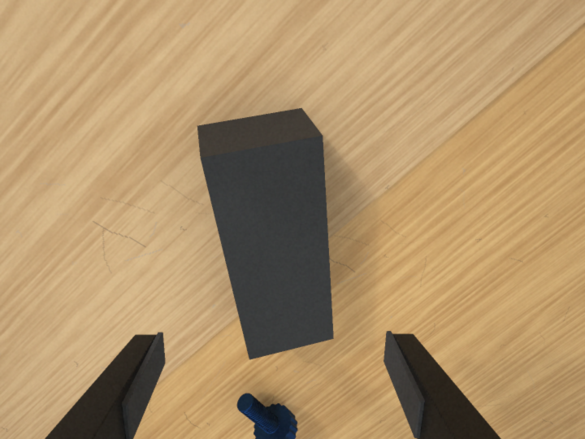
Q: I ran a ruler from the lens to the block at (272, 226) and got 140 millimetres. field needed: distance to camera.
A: According to the information above, 140 millimetres.
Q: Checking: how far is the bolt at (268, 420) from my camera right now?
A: 225 millimetres from the camera.
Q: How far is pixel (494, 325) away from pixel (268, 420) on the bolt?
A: Straight line: 147 millimetres.
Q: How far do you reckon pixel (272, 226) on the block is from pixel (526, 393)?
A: It comes to 282 millimetres.
